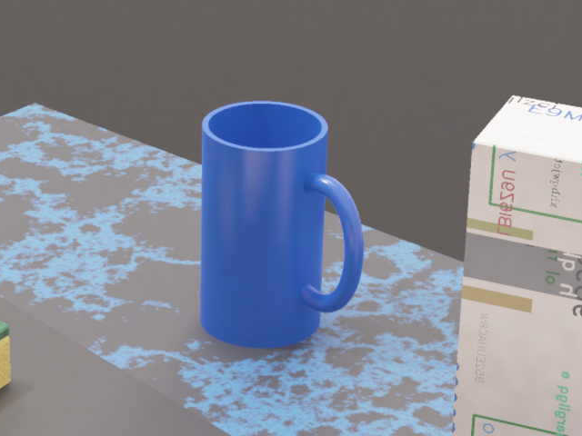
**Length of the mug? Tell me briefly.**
Roughly 0.13 m at its longest.

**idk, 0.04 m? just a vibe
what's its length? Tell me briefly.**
0.13 m, roughly.

